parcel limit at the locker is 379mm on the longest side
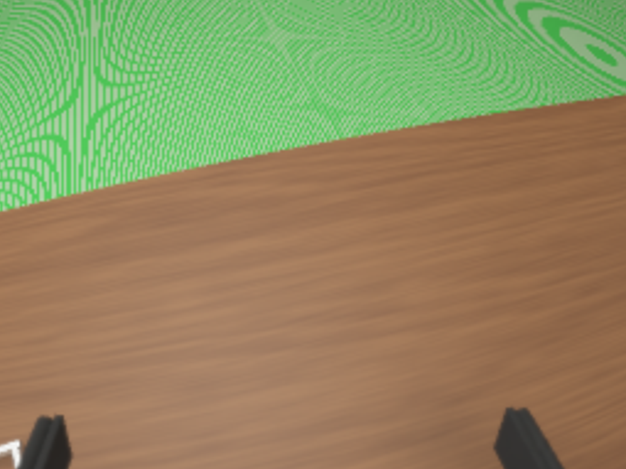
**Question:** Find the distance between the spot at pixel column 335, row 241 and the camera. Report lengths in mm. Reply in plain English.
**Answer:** Along the camera's viewing axis, the spot at pixel column 335, row 241 is 198mm out.

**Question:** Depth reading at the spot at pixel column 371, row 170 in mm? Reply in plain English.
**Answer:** The camera is separated from the spot at pixel column 371, row 170 by 220mm.

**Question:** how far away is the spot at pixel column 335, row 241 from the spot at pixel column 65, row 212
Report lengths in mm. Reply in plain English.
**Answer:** The straight-line distance between the spot at pixel column 65, row 212 and the spot at pixel column 335, row 241 is 101mm.

